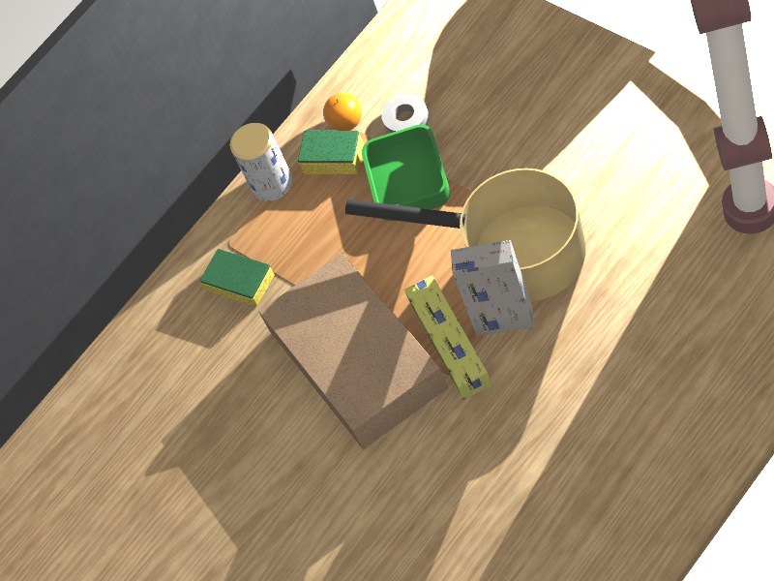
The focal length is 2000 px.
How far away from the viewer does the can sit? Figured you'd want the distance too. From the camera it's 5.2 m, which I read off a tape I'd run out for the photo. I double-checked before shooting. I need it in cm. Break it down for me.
Distance = 520.0 cm (given)
There's nothing to calculate: the depth is 520.0 cm.
